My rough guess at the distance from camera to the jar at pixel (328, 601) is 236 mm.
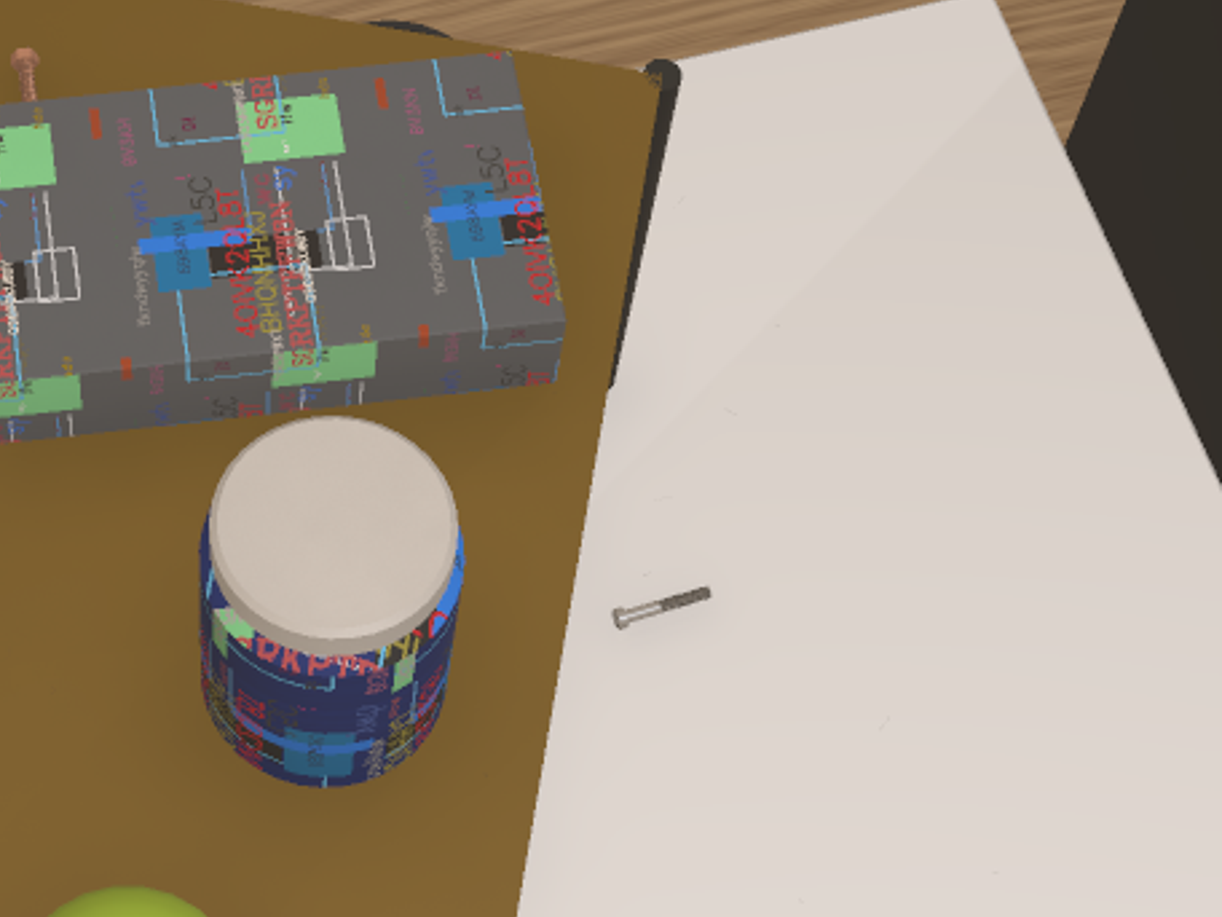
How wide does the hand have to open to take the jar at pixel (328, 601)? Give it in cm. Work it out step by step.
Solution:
Distance ≈ 85.5 cm
Edges: (202, 601), (456, 601)
Span in the image = 456 − 202 = 254 px
Focal length ≈ 3220 px
Physical span = distance × span in the image / focal length = 85.5 × 254 / 3220 = 6.7 cm
